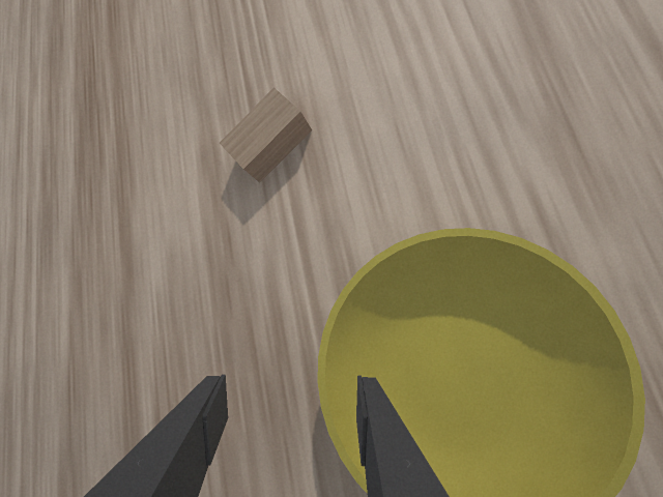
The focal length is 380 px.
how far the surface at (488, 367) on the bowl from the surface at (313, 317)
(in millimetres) I'd say 75 millimetres.
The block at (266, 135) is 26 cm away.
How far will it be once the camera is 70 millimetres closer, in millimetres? That comes to 190 millimetres.
